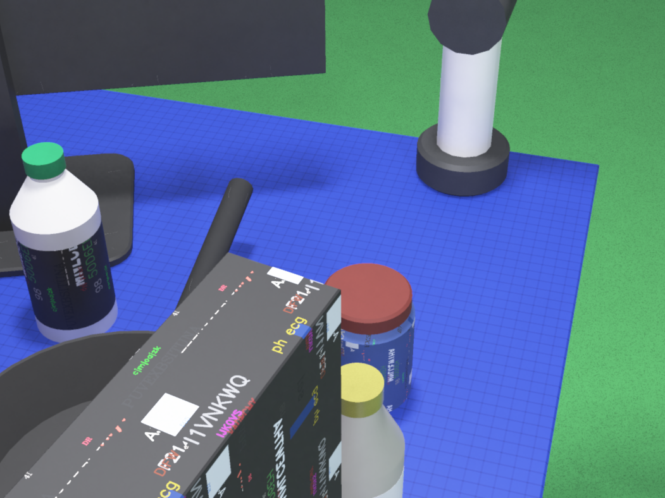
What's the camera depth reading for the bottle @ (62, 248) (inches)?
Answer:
The depth is 31.5 inches.
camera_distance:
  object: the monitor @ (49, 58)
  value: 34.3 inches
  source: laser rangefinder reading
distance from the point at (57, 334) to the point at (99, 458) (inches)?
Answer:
It comes to 19 inches.
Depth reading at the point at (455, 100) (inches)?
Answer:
37.3 inches from the camera.
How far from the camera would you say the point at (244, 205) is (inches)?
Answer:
34.7 inches from the camera.
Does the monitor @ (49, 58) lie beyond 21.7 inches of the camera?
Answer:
Yes
